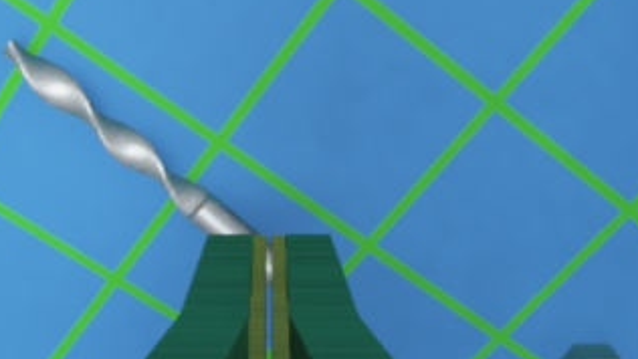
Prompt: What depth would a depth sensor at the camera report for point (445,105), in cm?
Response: About 16.9 cm.

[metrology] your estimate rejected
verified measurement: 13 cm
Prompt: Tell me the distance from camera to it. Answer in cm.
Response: Using the given value, 13 cm.

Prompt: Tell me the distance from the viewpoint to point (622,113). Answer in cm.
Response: 13.3 cm.

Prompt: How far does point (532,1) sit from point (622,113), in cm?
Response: 2.7 cm

